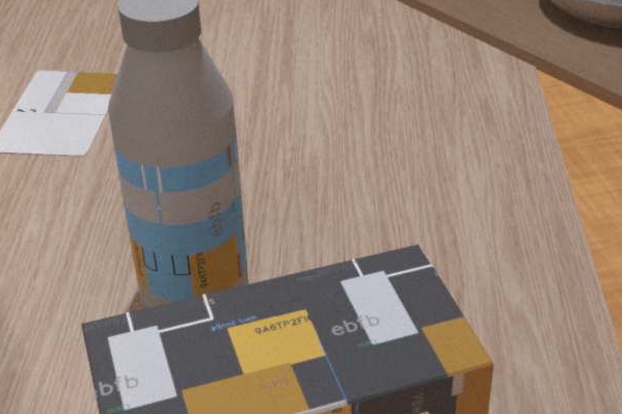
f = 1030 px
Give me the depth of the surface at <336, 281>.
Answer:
367 millimeters
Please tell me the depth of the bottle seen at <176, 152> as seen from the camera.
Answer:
404 millimeters
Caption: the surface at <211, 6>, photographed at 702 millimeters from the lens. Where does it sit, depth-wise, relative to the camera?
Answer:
702 millimeters
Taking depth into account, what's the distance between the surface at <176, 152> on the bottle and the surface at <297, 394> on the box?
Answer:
121 millimeters
